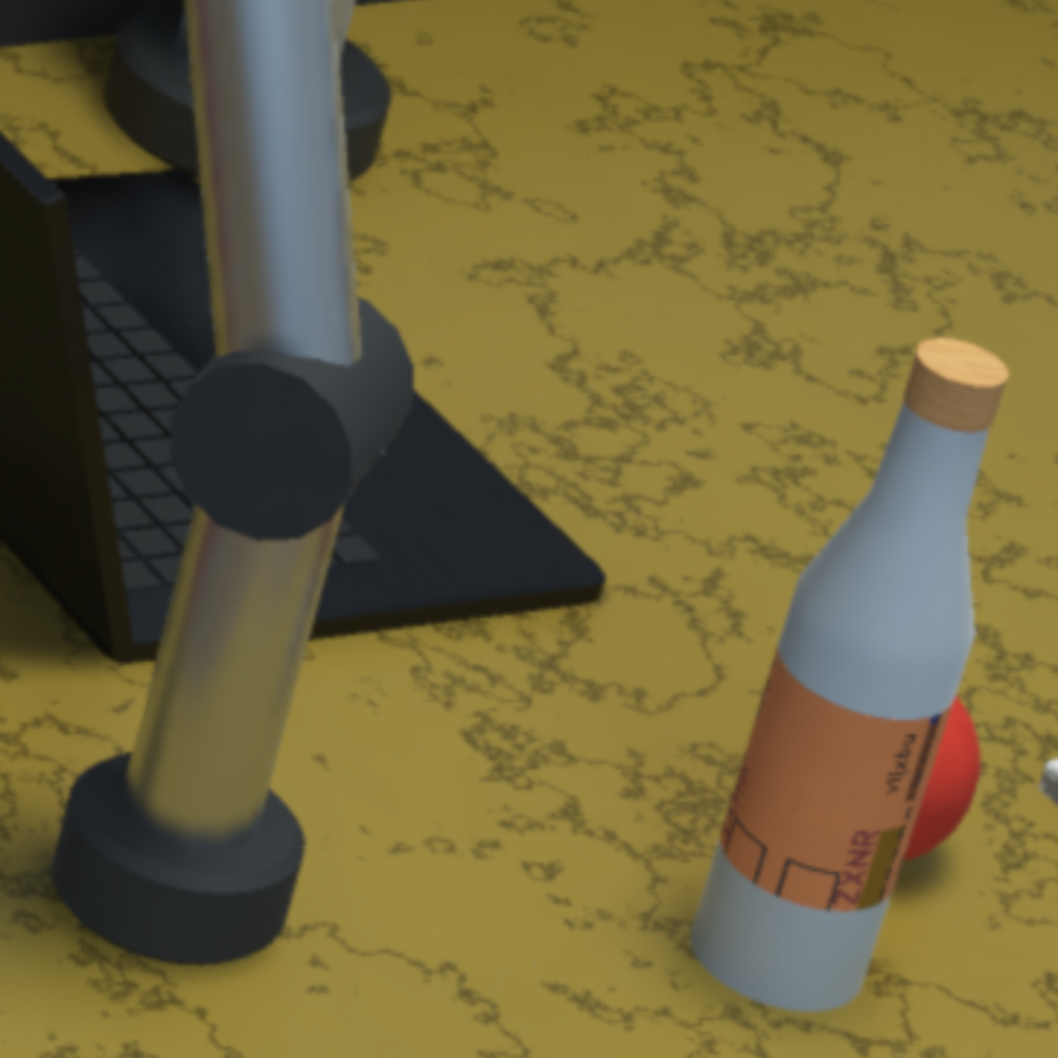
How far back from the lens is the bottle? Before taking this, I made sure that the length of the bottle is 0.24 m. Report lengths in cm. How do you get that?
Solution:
True span ≈ 24.0 cm (as stated)
Endpoints: (761, 1002), (968, 346)
Span in the image = √((968 - 761)² + (1002 - 346)²) = 688 px
Focal length ≈ 5460 px
Distance from the camera = focal length × true span / span in the image = 5460 × 24.0 / 688 = 190.5 cm
